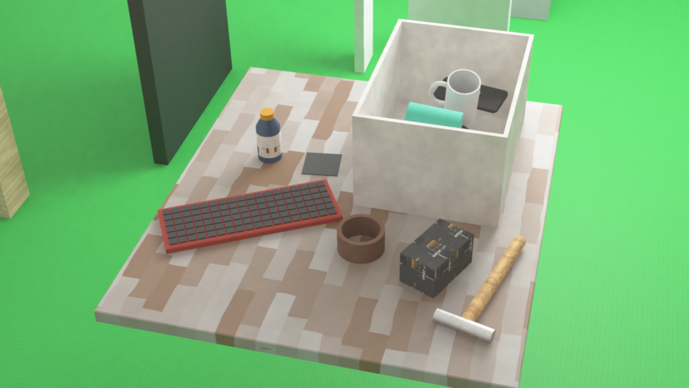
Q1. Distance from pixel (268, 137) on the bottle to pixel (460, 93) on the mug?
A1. Estimated: 0.42 meters.

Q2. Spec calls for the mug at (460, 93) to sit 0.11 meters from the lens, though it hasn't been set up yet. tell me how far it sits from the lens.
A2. Its depth is about 2.07 meters.

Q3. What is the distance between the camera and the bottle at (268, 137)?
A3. Depth: 2.14 meters.

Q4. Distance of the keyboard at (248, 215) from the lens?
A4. Its depth is about 2.01 meters.

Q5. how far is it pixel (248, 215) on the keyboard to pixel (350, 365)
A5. I get 0.42 meters.

